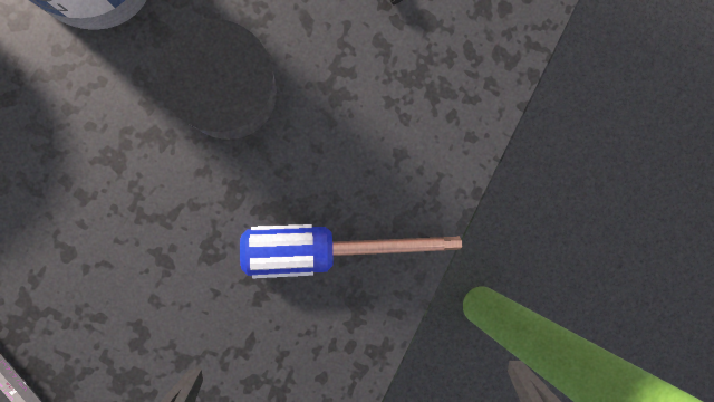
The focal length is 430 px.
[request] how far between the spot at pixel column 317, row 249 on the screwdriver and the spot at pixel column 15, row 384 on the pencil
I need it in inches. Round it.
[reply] 6
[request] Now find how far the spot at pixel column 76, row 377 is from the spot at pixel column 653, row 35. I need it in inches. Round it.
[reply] 51
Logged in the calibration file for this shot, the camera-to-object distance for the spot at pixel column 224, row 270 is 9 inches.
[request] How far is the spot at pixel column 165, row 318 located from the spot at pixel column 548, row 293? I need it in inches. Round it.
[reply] 40
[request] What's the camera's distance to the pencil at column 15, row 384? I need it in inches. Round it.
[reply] 8
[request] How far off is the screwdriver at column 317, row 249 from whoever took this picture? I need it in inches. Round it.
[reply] 8
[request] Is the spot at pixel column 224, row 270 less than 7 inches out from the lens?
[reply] no
